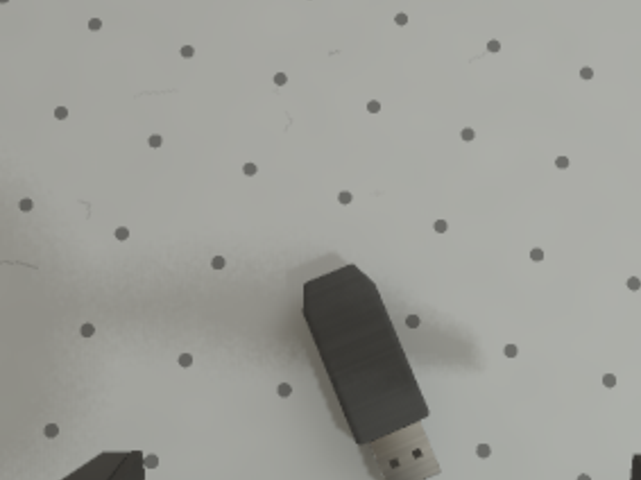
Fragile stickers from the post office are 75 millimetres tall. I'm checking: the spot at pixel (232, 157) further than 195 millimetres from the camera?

No

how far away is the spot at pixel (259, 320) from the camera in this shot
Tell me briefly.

159 millimetres from the camera.

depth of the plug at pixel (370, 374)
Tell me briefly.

148 millimetres.

